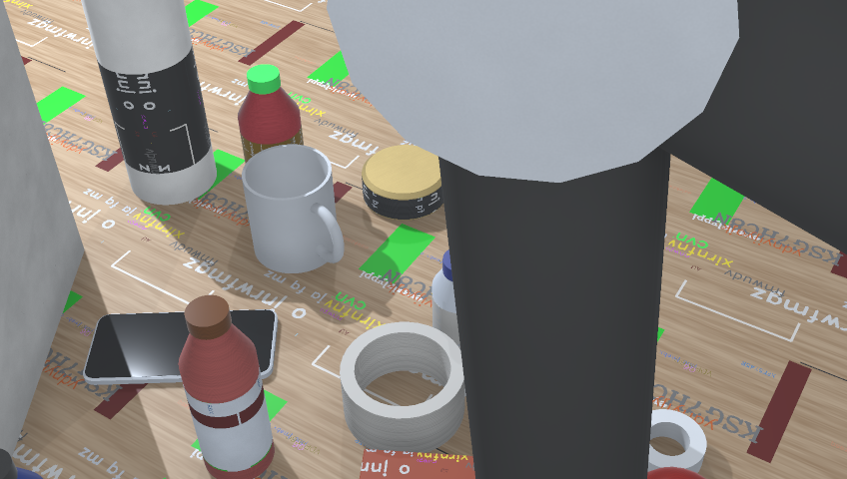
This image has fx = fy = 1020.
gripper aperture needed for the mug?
77 millimeters

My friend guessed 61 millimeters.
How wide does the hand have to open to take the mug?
77 millimeters

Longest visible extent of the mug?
120 millimeters

